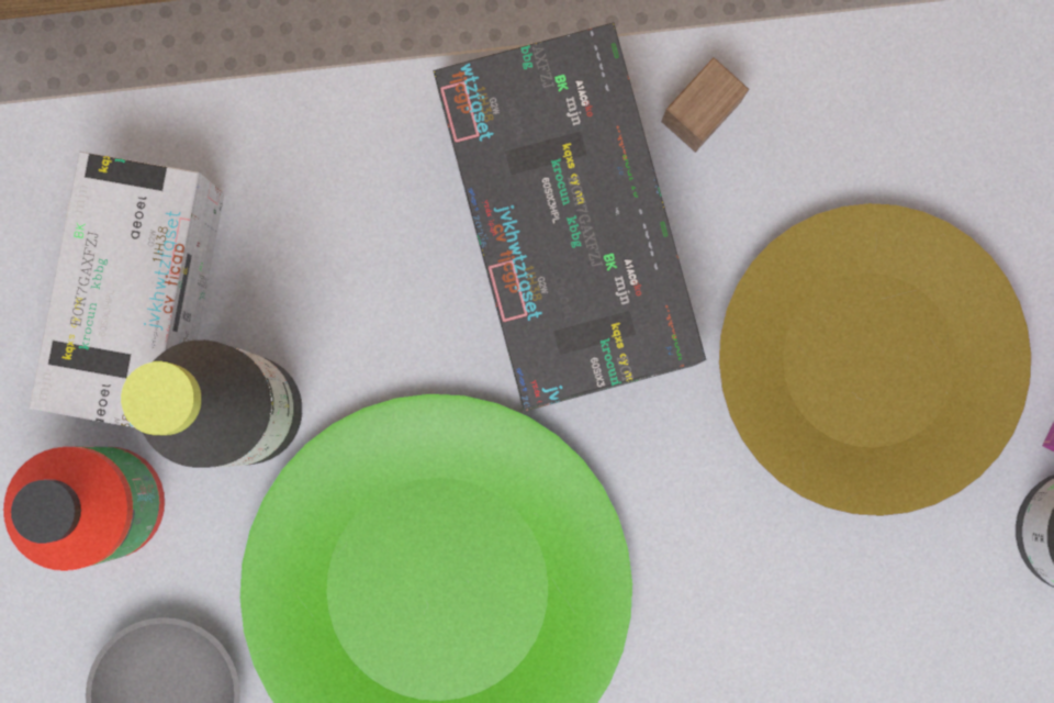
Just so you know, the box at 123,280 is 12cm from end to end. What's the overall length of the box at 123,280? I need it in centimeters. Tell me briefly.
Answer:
12cm, as you mentioned.
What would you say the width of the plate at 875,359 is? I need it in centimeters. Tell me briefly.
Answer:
15.2cm
